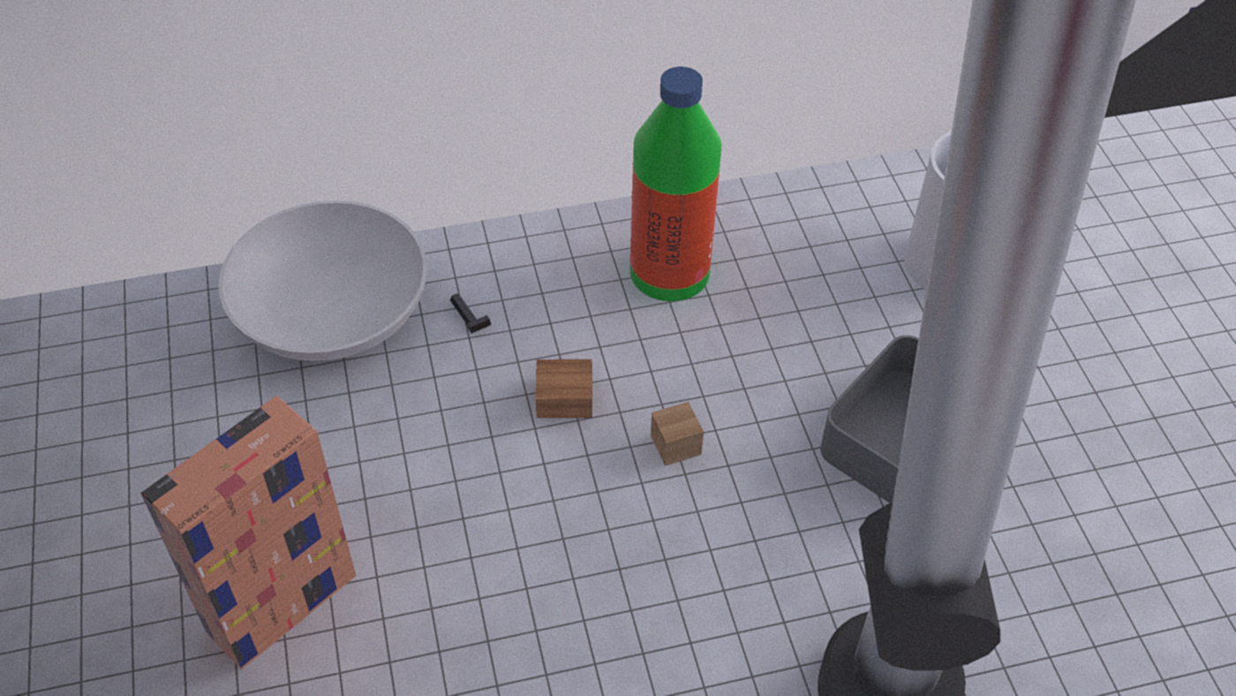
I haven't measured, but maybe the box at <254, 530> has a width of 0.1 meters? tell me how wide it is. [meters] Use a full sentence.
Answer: The width across the box at <254, 530> works out to 0.106 meters.
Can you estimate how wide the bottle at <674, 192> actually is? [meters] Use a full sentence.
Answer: In reality, the bottle at <674, 192> is 0.064 meters wide.
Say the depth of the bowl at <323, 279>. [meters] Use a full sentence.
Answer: The bowl at <323, 279> has a depth from the camera of 1.095 meters.
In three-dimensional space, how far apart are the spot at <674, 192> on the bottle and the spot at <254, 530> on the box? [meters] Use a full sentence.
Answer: The direct distance between the spot at <674, 192> on the bottle and the spot at <254, 530> on the box works out to 0.39 meters.
